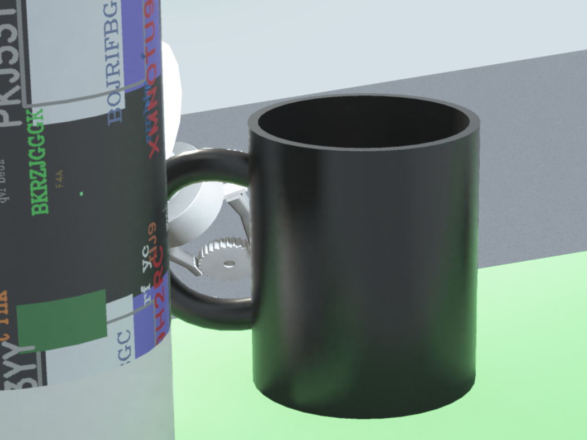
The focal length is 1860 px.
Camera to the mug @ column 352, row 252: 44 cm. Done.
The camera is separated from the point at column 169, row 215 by 131 cm.
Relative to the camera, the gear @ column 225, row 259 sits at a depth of 141 cm.
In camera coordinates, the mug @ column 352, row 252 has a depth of 44 cm.
